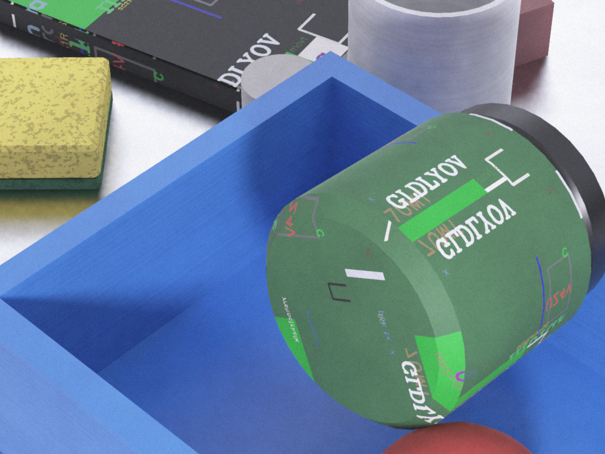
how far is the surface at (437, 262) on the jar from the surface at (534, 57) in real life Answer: approx 31.1 centimetres
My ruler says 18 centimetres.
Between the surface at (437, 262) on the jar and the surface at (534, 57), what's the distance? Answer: 18 centimetres
